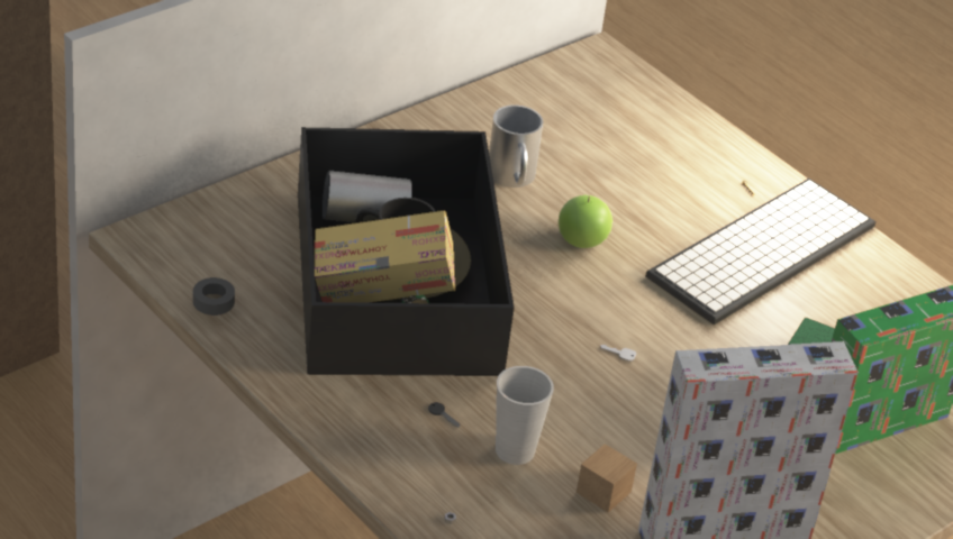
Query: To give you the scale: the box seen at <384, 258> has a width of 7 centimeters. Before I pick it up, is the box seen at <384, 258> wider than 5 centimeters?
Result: yes
